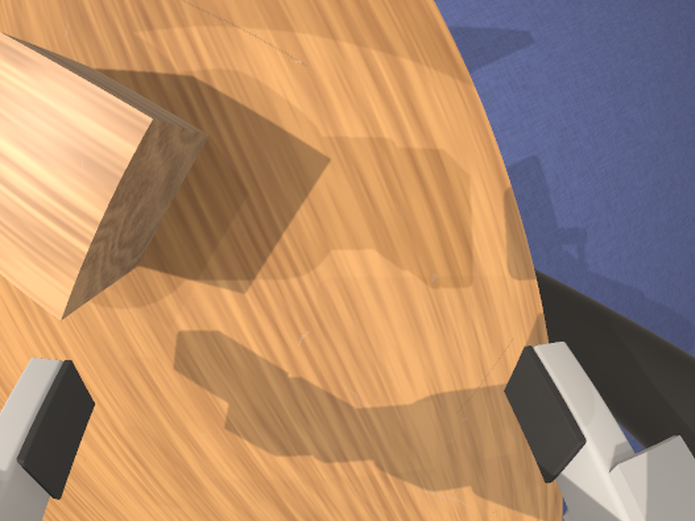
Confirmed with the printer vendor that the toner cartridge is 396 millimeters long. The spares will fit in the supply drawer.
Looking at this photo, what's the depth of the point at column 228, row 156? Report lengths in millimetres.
104
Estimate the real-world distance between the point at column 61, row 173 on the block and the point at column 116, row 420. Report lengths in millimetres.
104
